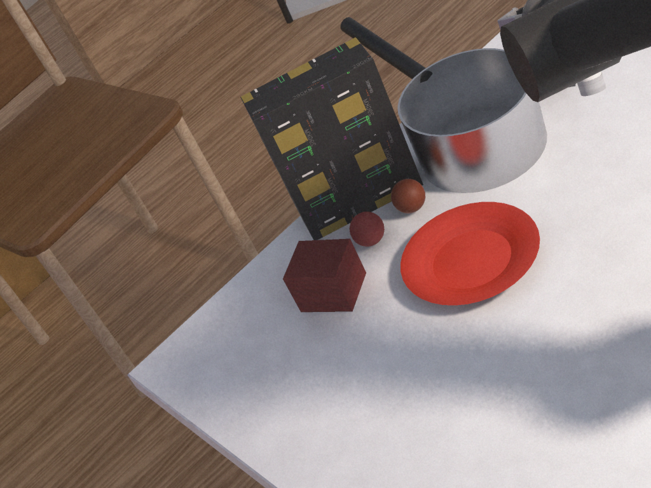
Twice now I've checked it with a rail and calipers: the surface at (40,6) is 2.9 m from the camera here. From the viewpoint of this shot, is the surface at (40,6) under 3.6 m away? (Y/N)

Y

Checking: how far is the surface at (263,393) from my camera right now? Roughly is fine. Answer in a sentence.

That's 0.9 m.

